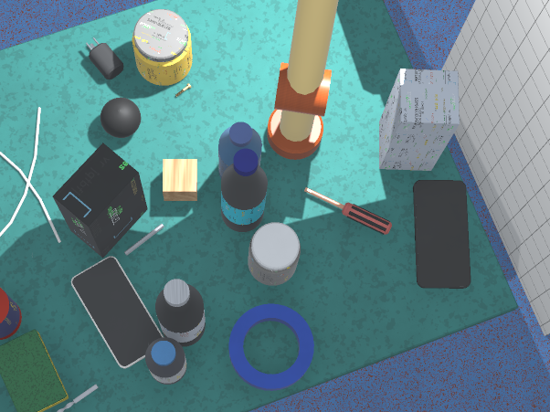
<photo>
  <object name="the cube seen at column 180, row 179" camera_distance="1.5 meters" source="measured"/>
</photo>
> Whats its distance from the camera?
Relative to the camera, the cube seen at column 180, row 179 sits at a depth of 1.5 meters.
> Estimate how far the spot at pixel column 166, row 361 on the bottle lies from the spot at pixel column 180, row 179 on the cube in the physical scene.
The Euclidean distance from the spot at pixel column 180, row 179 on the cube to the spot at pixel column 166, row 361 on the bottle measures 0.27 meters.
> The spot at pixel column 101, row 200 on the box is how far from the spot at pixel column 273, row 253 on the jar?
Measured in 3D, the distance from the spot at pixel column 273, row 253 on the jar to the spot at pixel column 101, row 200 on the box is 0.23 meters.
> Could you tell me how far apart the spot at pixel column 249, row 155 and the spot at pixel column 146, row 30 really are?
A string stretched from the spot at pixel column 249, row 155 to the spot at pixel column 146, row 30 would measure 0.3 meters.
